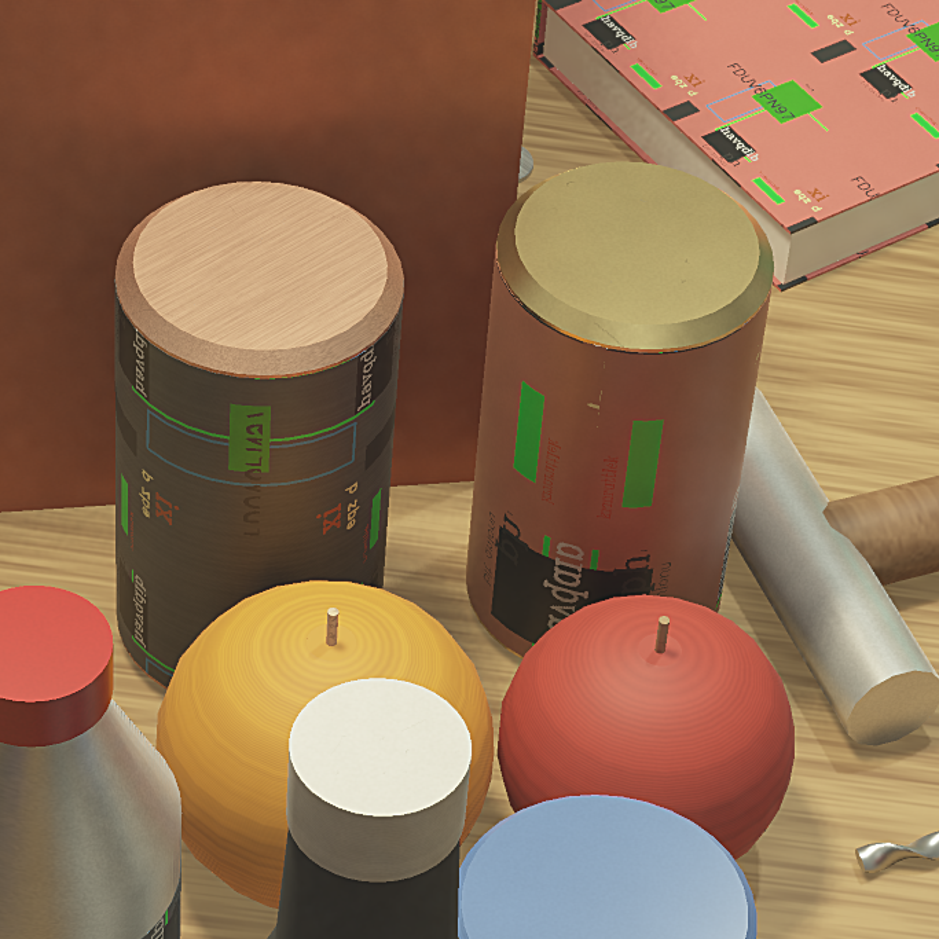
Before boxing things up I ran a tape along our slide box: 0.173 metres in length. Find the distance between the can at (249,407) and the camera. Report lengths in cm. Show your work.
True span ≈ 9.7 cm
Opposite edges: (258, 182), (260, 591)
Apparent span = √((260 − 258)² + (591 − 182)²) = 409 px
Focal length ≈ 3710 px
Distance = focal length × true span / apparent span = 3710 × 9.7 / 409 = 88.0 cm
